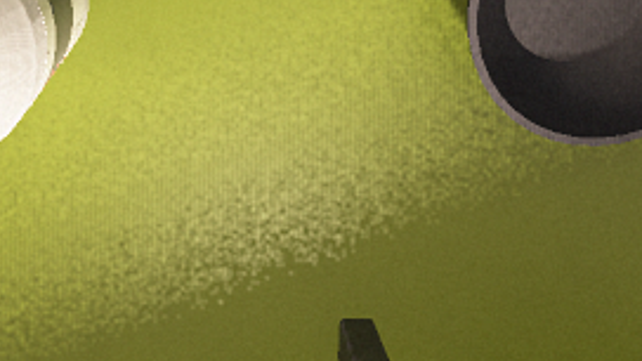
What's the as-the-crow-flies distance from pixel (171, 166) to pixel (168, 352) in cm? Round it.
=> 9 centimeters
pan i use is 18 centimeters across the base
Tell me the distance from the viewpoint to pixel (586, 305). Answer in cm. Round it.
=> 36 centimeters
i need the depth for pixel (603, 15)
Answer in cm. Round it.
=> 31 centimeters
